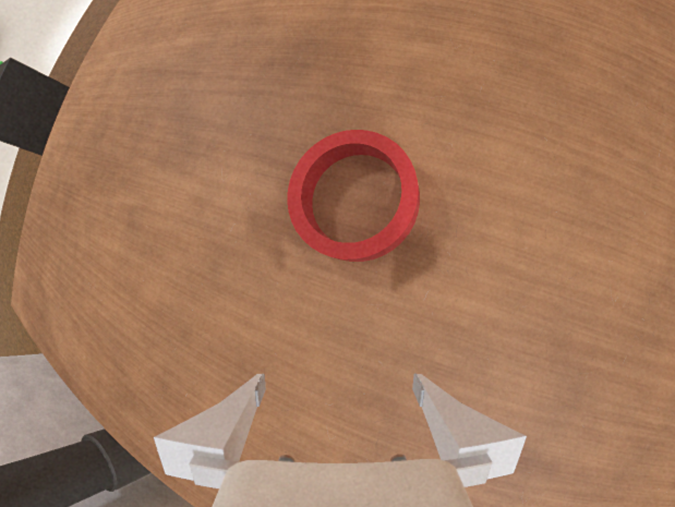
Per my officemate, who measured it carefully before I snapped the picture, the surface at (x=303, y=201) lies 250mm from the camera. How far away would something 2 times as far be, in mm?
500mm.
